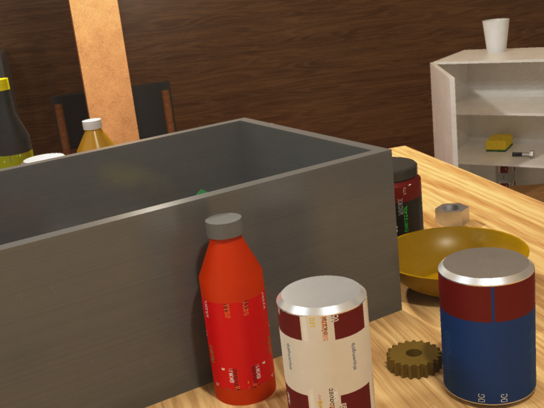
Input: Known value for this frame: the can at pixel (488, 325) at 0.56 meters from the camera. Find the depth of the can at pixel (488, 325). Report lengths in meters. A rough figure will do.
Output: 0.56
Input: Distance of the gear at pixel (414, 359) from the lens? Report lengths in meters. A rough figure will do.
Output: 0.64
